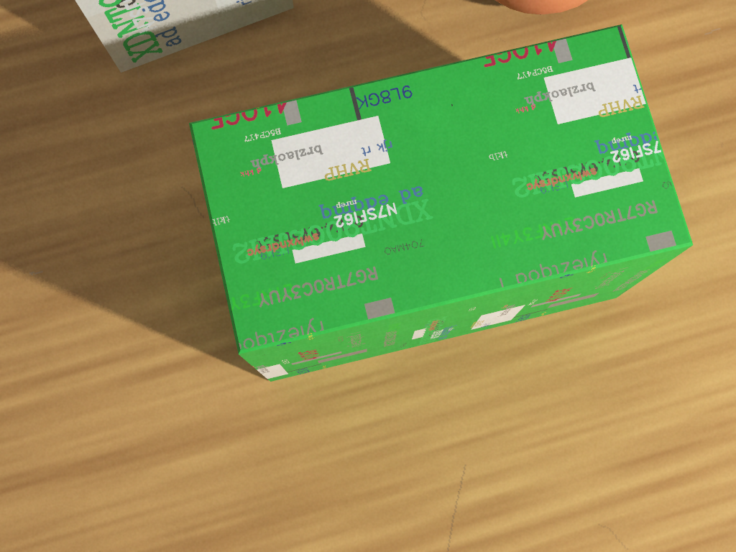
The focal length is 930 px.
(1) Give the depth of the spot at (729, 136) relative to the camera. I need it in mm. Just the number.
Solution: 323
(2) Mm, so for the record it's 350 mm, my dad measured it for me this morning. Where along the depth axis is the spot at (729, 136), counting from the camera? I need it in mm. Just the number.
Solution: 350
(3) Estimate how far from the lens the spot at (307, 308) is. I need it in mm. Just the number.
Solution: 252
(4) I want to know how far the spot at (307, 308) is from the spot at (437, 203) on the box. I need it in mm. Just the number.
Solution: 47
